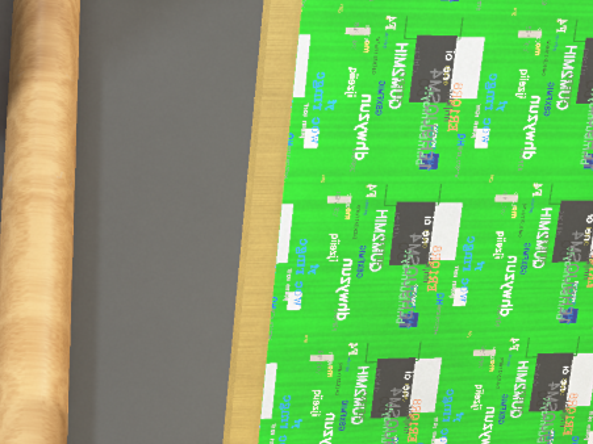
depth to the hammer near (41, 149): 725 mm
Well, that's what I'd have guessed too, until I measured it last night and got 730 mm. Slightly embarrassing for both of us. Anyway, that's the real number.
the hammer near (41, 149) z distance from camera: 730 mm
